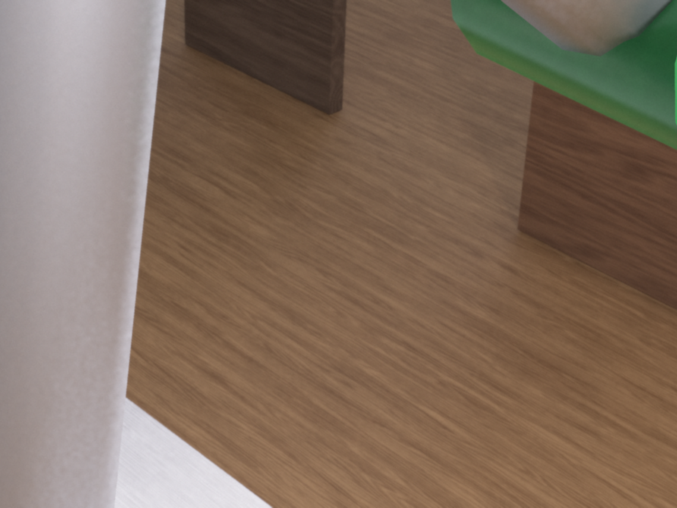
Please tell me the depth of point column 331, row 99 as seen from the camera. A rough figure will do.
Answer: 114 inches
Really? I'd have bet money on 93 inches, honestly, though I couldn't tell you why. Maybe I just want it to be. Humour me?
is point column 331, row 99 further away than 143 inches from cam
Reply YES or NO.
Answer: NO
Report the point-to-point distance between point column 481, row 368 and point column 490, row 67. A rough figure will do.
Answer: 44 inches
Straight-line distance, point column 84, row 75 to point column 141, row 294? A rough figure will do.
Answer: 82 inches
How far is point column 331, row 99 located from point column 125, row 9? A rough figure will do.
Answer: 104 inches
